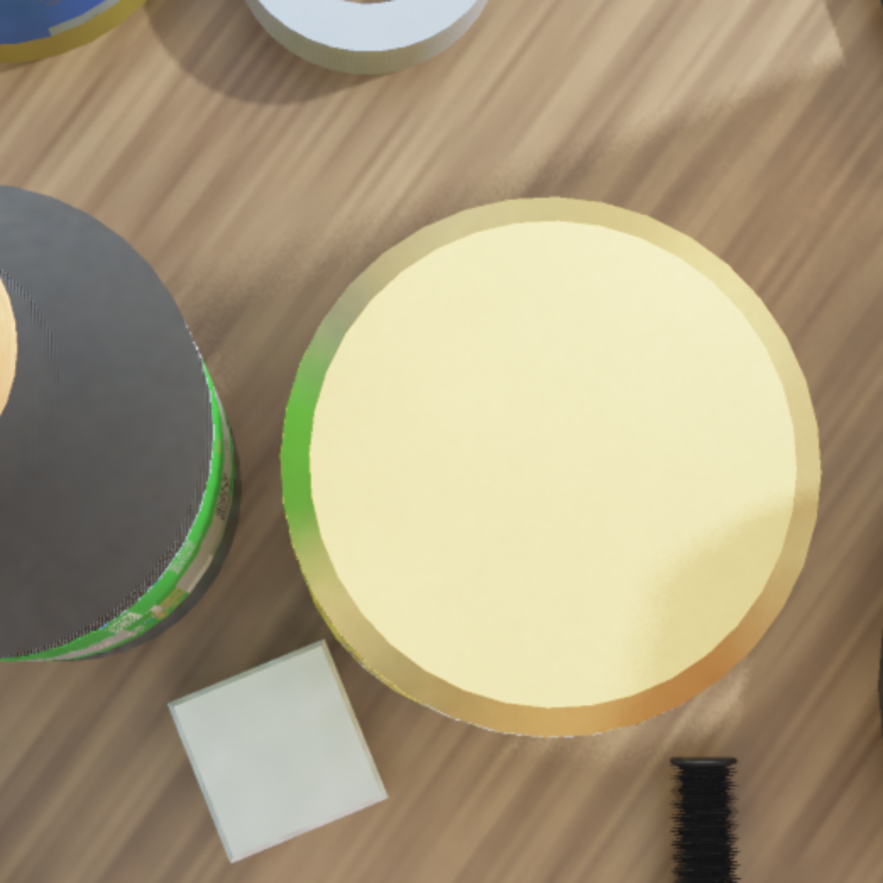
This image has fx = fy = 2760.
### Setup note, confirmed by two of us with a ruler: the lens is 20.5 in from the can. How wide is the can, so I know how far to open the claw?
4 in

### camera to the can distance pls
20.5 in

